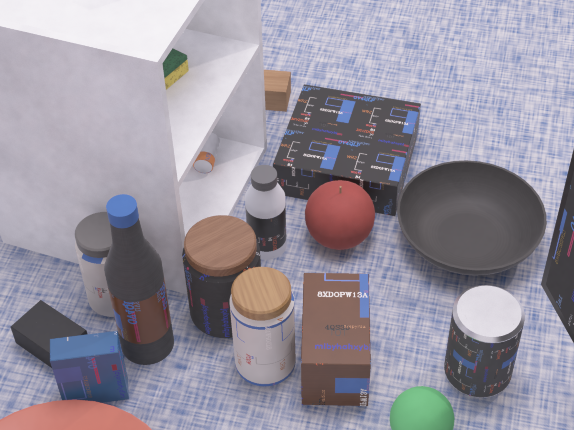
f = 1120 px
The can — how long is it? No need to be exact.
Looks like 13 centimetres.
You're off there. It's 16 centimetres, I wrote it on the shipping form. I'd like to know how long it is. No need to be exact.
16 centimetres, as you mentioned.
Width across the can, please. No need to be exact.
9 centimetres wide.
